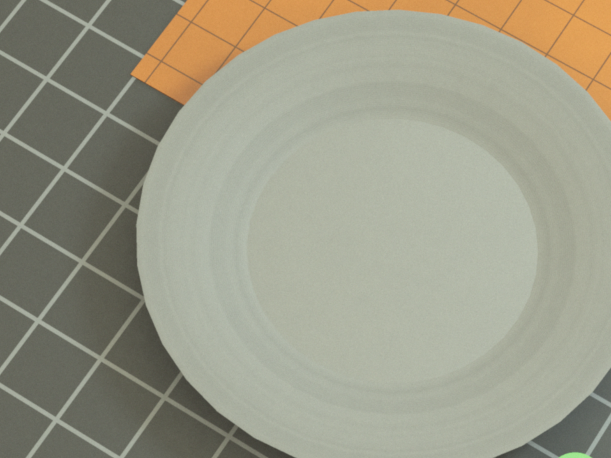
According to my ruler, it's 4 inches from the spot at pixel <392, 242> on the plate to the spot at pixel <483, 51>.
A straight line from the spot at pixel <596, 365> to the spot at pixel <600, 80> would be 6 inches long.
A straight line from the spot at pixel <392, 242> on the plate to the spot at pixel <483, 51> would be 4 inches long.
